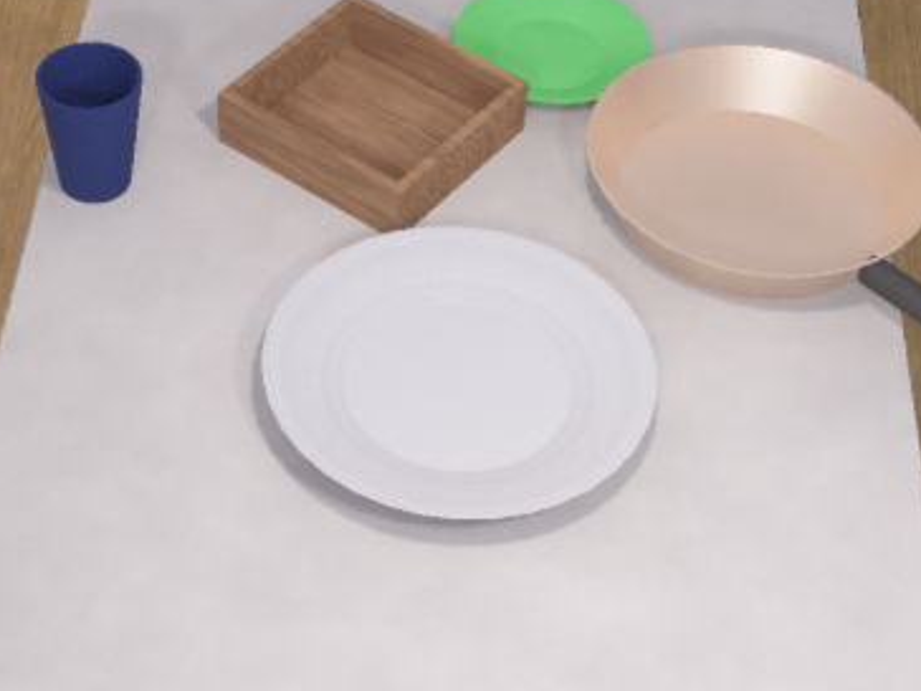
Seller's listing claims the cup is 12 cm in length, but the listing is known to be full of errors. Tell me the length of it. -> About 11 cm.
